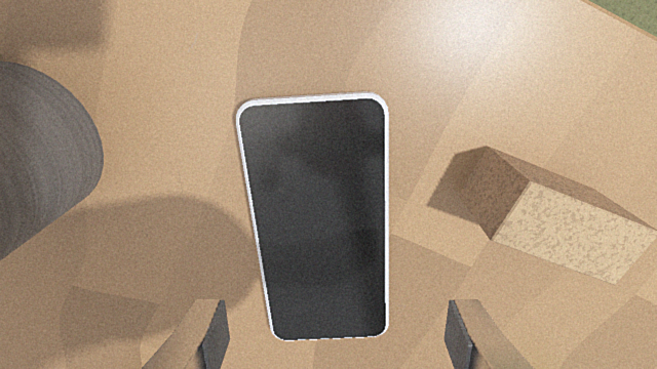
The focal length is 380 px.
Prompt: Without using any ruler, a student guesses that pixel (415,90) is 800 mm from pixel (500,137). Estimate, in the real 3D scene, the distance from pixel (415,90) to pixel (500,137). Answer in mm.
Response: 52 mm

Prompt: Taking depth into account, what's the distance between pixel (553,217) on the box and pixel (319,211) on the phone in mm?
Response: 109 mm

